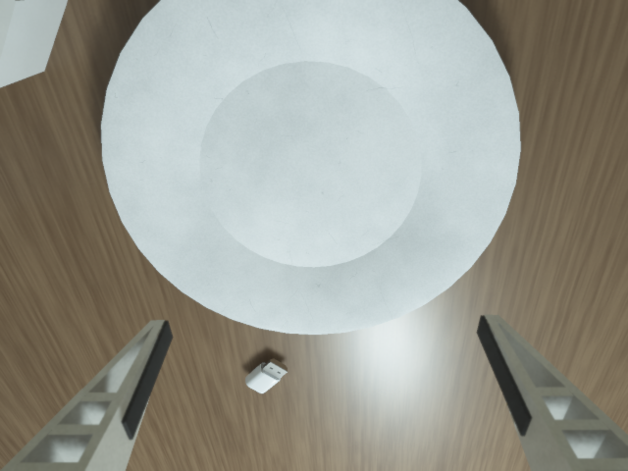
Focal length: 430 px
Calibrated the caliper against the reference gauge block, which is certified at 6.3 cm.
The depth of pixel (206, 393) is 30.1 cm.
